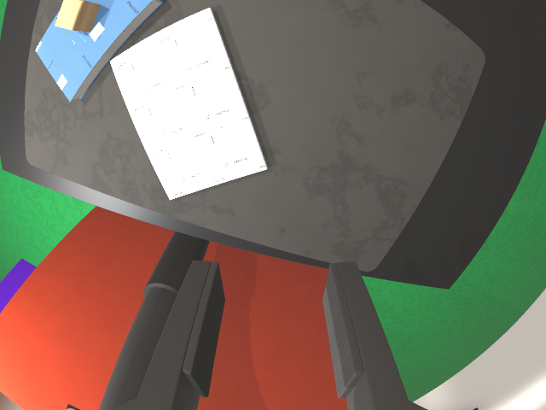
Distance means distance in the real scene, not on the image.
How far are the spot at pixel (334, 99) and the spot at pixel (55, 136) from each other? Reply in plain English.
My estimate is 0.42 m.

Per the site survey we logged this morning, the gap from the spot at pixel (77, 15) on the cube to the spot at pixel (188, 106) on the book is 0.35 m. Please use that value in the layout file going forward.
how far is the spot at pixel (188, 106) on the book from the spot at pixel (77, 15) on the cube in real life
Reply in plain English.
It's 0.35 m.

